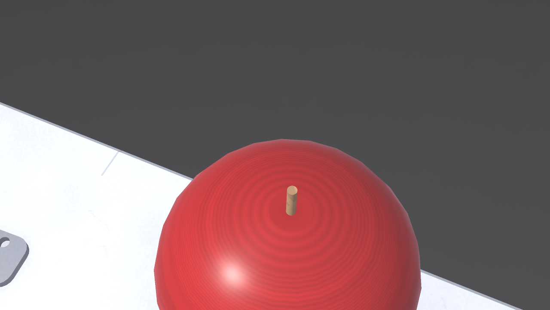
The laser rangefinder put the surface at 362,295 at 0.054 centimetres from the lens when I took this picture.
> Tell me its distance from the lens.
0.054 centimetres can't be right. It looks like about 16.4 centimetres.
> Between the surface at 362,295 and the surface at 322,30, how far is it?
112.9 centimetres
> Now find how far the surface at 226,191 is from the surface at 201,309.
3 centimetres
